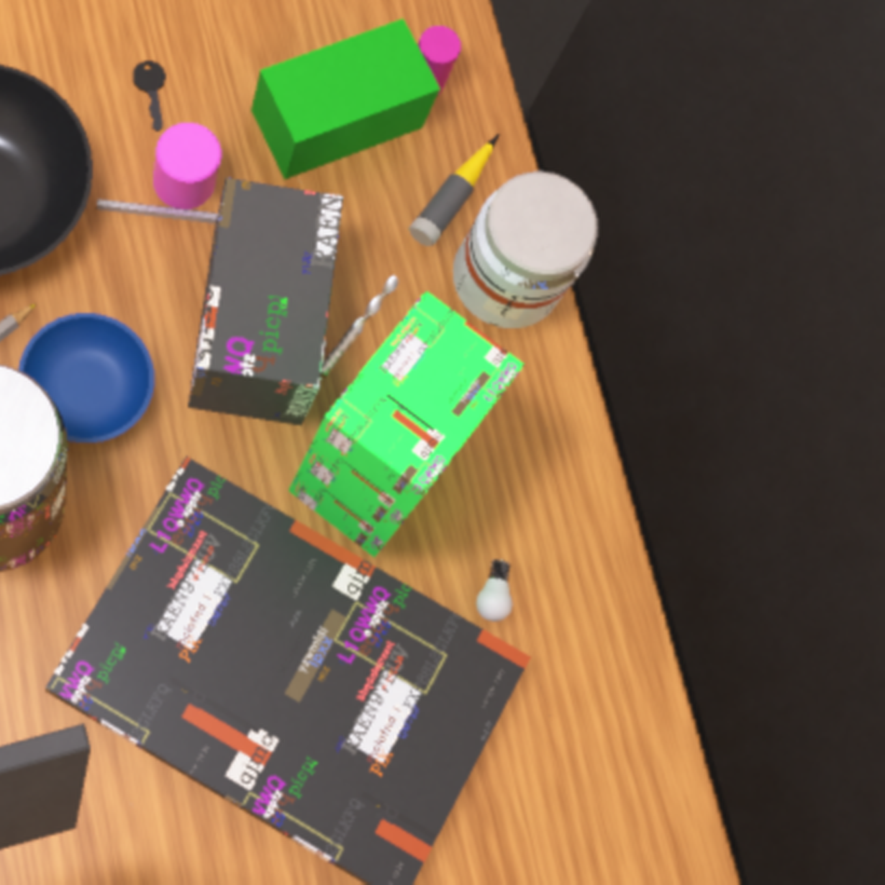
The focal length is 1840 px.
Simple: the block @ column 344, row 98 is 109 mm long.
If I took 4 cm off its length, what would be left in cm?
6.9 cm
